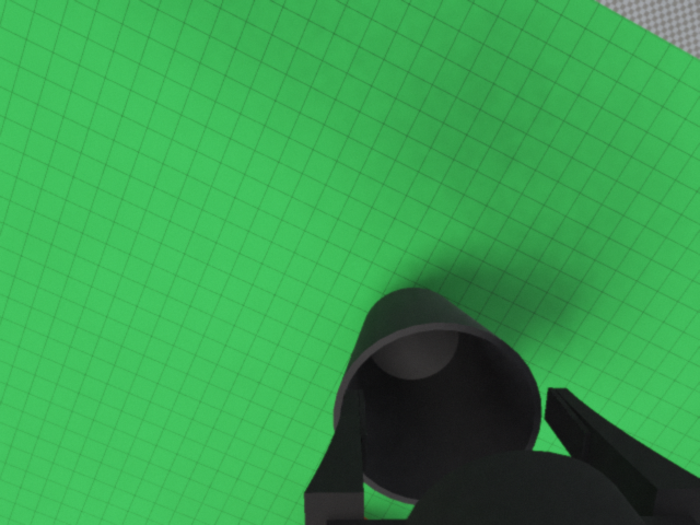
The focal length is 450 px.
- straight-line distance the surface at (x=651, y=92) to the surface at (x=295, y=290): 0.218 metres
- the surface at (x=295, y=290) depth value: 0.263 metres
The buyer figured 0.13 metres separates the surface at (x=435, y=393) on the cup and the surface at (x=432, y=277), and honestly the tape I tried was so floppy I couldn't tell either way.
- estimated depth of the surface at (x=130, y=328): 0.271 metres
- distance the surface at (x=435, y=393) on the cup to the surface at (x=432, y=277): 0.066 metres
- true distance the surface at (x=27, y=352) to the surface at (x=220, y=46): 0.217 metres
